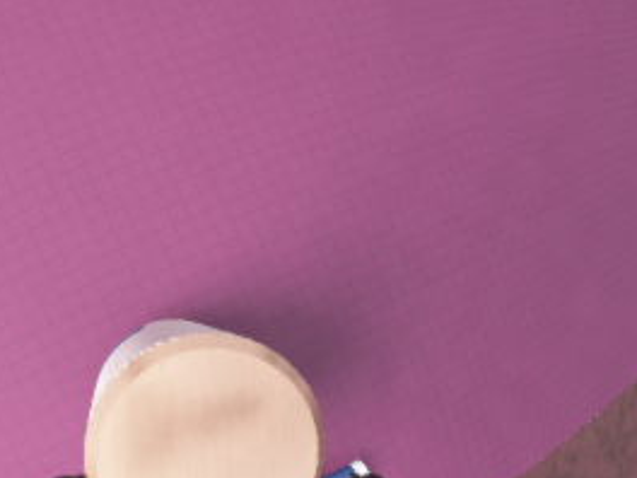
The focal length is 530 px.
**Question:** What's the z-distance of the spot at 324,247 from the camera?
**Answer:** I'd estimate 27.7 cm.

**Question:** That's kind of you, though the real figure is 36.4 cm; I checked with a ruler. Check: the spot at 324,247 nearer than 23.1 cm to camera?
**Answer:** no

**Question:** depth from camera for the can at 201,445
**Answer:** It's 18.1 cm away.

